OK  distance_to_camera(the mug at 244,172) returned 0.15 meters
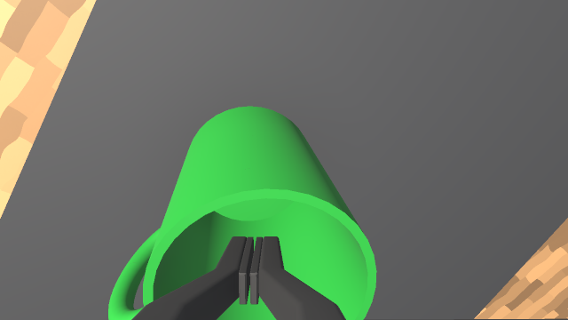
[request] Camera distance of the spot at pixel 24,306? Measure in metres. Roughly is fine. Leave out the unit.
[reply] 0.3
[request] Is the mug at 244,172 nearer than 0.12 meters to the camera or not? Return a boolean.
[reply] False
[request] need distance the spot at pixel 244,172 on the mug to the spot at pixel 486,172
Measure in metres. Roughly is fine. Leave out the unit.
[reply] 0.25
